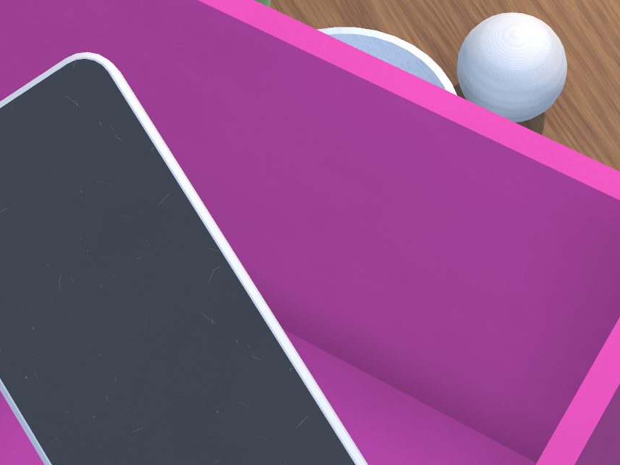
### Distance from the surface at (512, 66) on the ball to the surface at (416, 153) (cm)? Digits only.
16.4

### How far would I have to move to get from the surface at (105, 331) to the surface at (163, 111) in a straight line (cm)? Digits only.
9.9

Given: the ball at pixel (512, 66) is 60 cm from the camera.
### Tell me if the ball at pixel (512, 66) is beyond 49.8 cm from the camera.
Yes.

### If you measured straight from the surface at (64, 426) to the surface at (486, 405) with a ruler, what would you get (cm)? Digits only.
16.7

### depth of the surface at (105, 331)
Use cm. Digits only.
42.7

